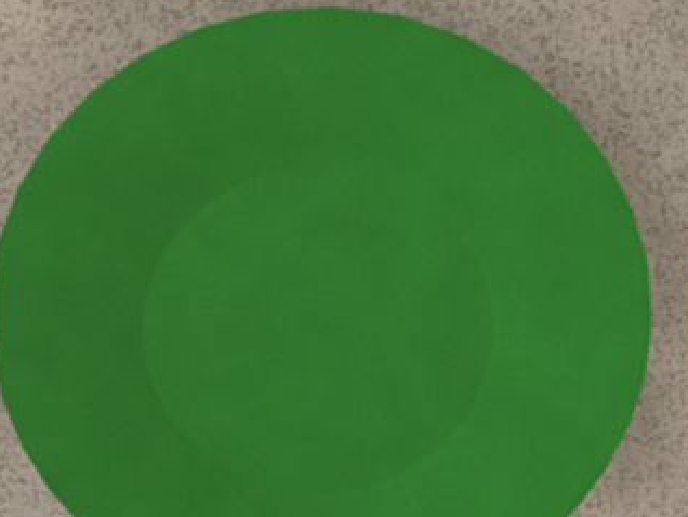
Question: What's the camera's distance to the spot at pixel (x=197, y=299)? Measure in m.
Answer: Roughly 0.212 m.

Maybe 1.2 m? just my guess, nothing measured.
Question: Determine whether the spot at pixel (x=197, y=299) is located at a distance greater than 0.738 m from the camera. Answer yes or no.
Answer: No

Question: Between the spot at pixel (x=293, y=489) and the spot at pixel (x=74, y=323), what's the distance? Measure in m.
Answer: It's about 0.102 m.

